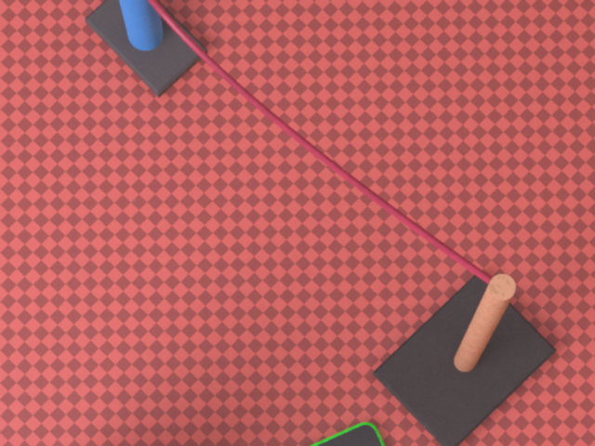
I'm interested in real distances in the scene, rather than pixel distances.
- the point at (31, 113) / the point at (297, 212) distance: 0.23 m
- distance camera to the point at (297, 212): 2.05 m
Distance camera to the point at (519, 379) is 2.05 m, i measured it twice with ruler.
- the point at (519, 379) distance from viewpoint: 2.05 m
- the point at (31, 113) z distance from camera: 2.1 m
